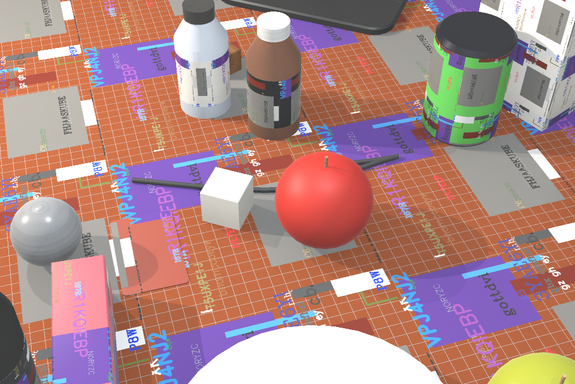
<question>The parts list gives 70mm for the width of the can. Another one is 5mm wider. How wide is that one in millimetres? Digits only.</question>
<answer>75</answer>
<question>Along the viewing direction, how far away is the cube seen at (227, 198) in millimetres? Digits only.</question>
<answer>663</answer>
